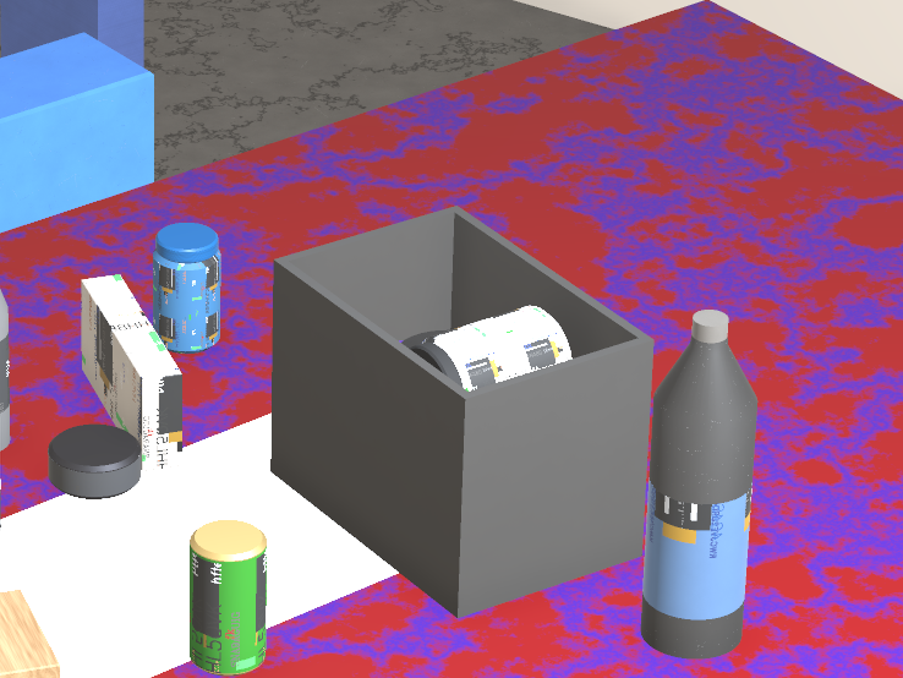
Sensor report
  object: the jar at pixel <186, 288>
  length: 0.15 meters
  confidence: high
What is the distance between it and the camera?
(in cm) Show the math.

Actual size ~ 15.0 cm (your figure)
Endpoints: (186, 223), (186, 353)
Size in the image = 353 - 223 = 130 px
Focal length ~ 5170 px
Depth = focal length * actual size / size in the image = 5170 * 15.0 / 130 = 596.5 cm
